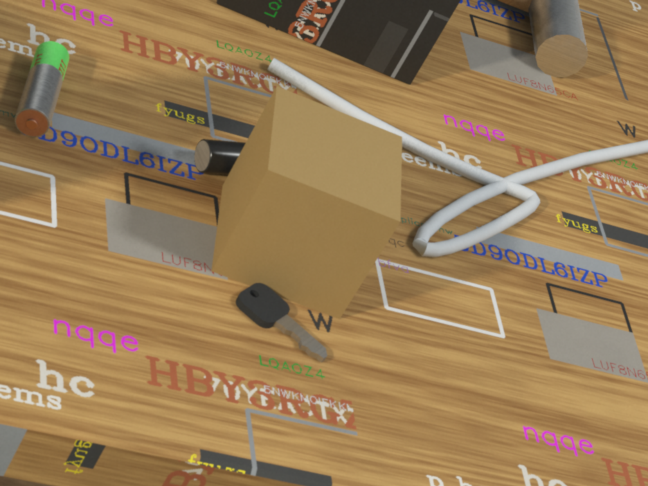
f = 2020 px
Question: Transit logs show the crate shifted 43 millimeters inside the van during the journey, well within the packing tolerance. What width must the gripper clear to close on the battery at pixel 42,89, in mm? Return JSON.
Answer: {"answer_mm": 14}

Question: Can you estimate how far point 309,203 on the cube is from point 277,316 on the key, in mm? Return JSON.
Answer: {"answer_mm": 49}

